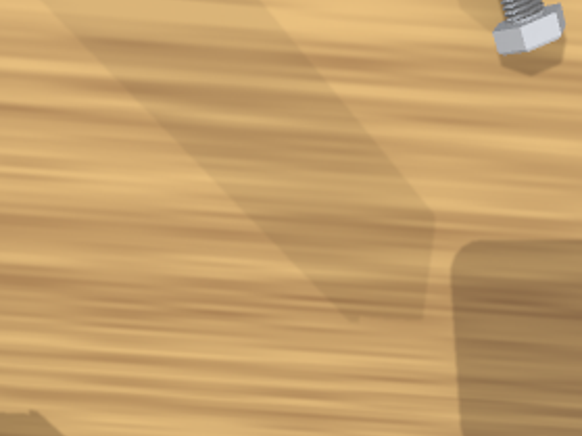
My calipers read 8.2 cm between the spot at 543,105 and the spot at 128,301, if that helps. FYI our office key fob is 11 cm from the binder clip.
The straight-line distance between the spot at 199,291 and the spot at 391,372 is 4.2 cm.
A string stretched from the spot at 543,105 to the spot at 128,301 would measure 8.2 cm.
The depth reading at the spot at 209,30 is 11.4 cm.
